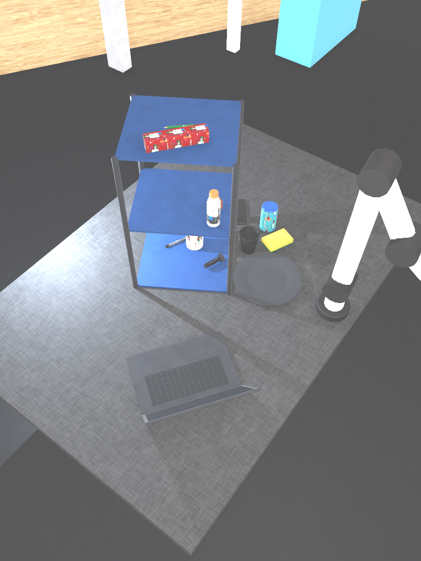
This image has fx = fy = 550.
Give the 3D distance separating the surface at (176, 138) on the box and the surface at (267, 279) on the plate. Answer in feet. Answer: 2.4 ft.
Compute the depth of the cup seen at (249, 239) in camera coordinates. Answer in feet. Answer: 7.3 ft.
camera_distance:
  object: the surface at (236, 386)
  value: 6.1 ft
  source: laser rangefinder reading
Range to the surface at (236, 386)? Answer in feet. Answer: 6.1 ft.
